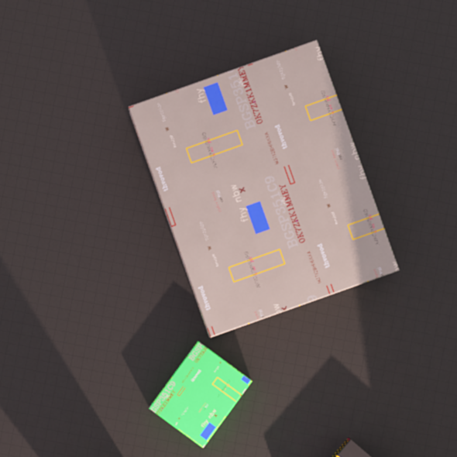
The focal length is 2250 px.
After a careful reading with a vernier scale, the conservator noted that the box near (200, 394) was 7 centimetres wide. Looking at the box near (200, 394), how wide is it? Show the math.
True span = 7.0 cm, as given
No estimate is needed, so the answer is 7.0 cm.
